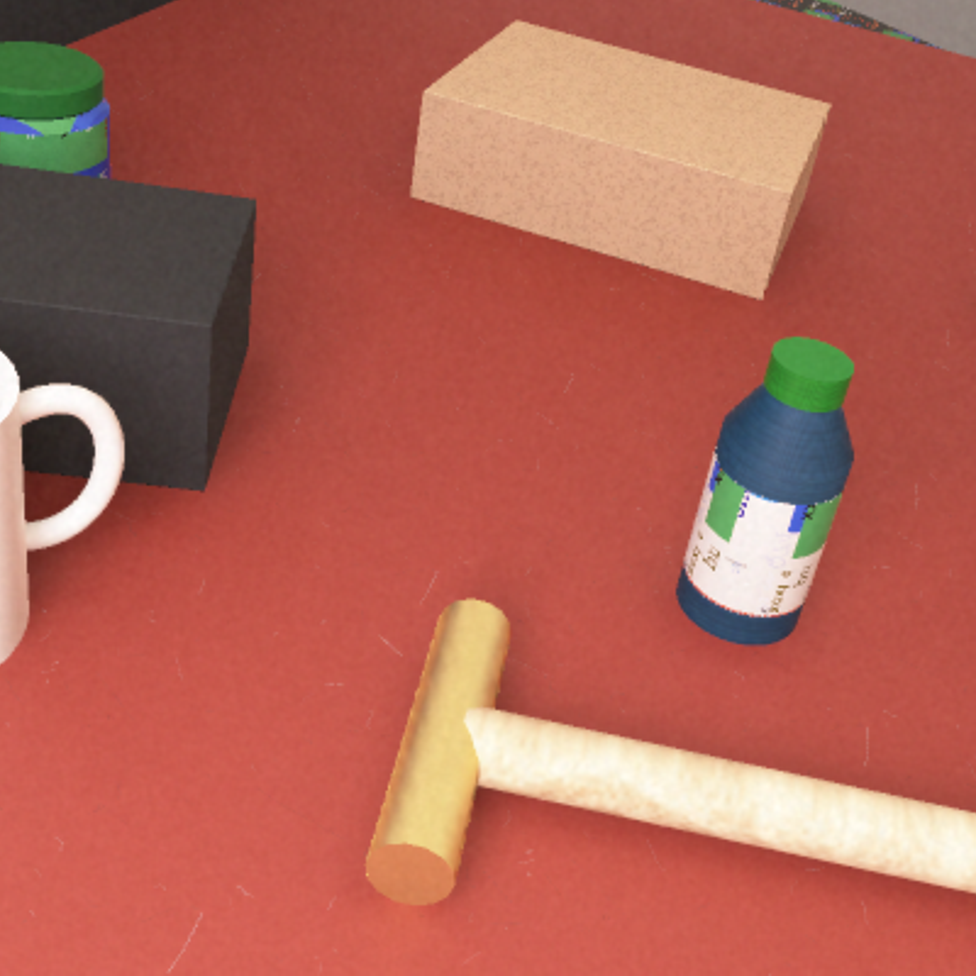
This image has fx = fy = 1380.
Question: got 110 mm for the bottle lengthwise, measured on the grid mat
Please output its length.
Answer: 110 mm.

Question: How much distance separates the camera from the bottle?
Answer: 454 mm.

